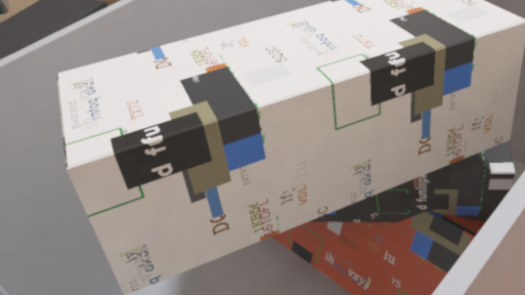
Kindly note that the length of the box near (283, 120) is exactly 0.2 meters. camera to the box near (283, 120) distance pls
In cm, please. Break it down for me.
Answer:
True size = 20.0 cm (from the question)
Edges: (76, 190), (513, 14)
Size in pixels = sqrt((513 - 76)^2 + (190 - 14)^2) = 471 px
Focal length: about 520 px
Distance = focal length * true size / size in pixels = 520 * 20.0 / 471 = 22.1 cm
